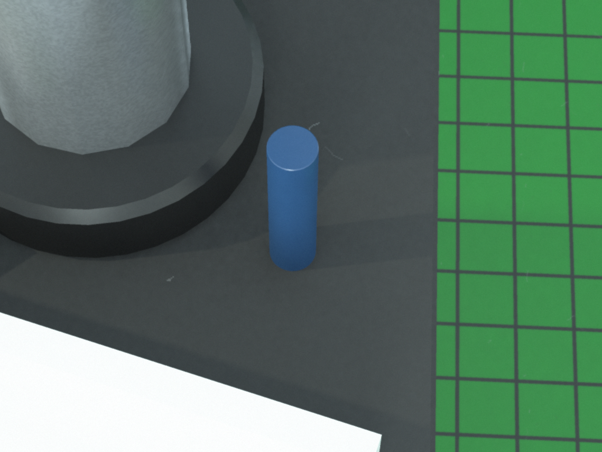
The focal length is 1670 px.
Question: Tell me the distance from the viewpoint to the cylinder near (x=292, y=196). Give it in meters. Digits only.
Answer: 0.566

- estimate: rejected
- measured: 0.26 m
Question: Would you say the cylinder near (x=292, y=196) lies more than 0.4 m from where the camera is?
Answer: no

